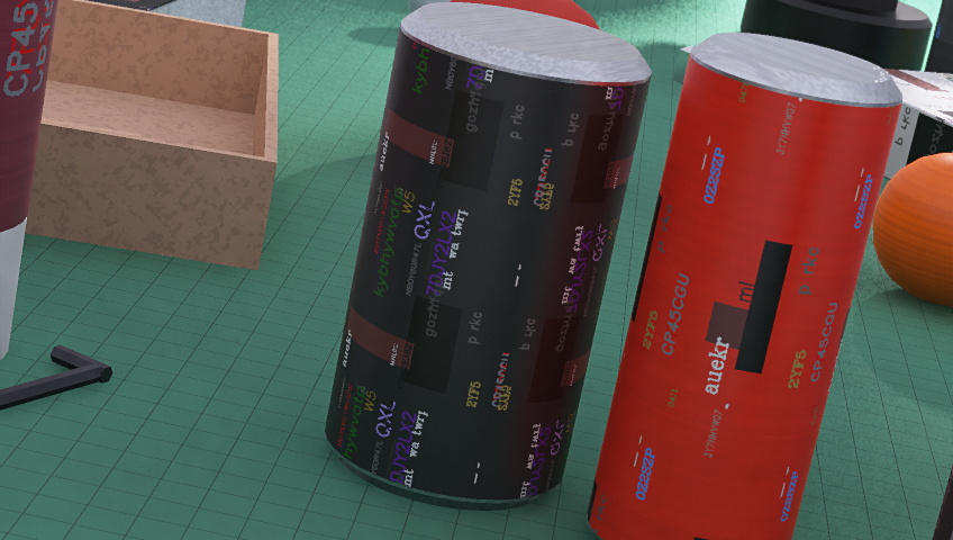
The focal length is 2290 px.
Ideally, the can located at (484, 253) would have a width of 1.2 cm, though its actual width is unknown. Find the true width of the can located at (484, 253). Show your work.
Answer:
Depth: about 59.5 cm
Edge pixels: (361, 232), (605, 285)
Span in pixels = sqrt((605 - 361)^2 + (285 - 232)^2) = 250 px
Actual span = depth * span in pixels / focal length = 59.5 * 250 / 2290 = 6.5 cm
